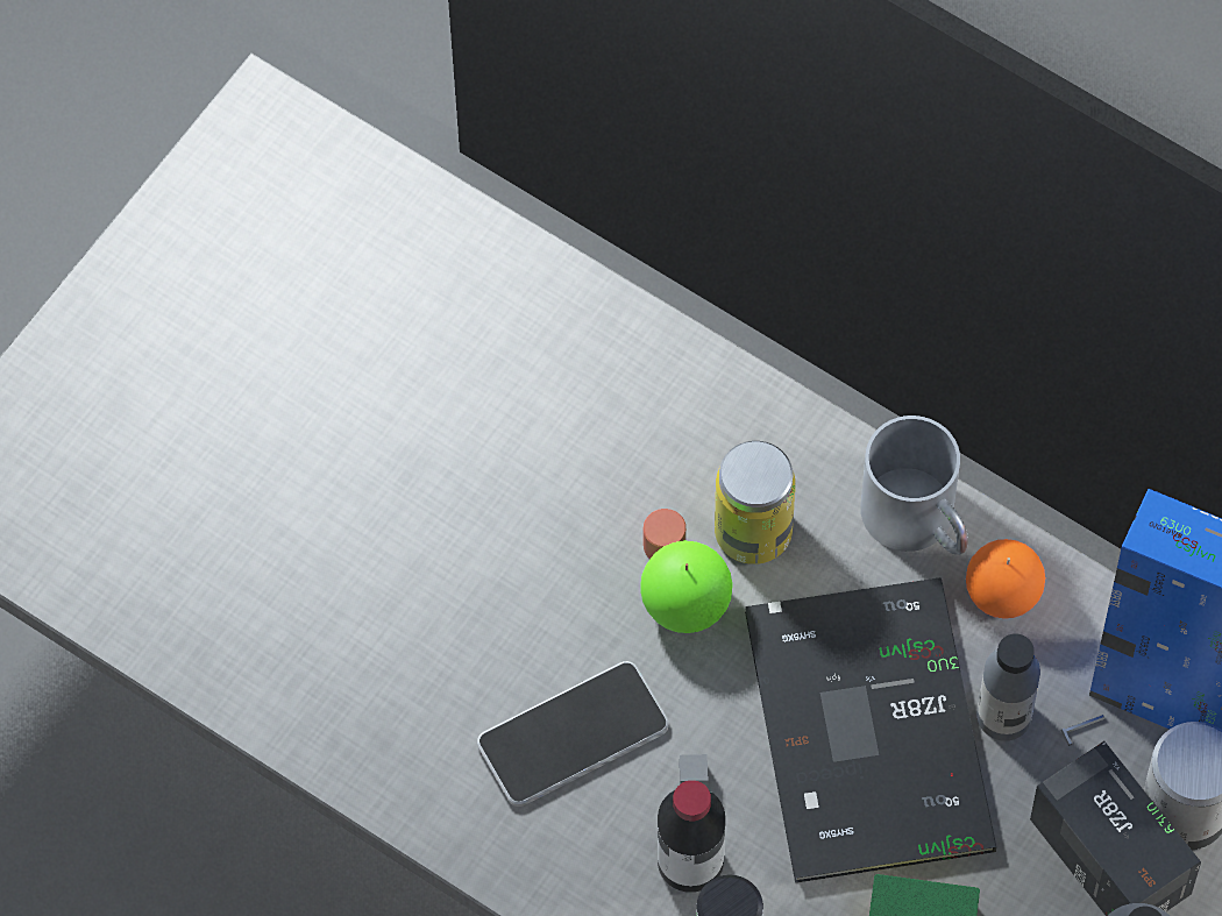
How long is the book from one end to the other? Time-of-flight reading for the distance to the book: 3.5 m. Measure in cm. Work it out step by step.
Depth = 350.0 cm, as given
Opposite edges: (845, 591), (896, 866)
Span in the image = √((896 − 845)² + (866 − 591)²) = 280 px
Focal length ≈ 4690 px
Physical span = depth × span in the image ÷ focal length = 350.0 × 280 ÷ 4690 = 20.9 cm
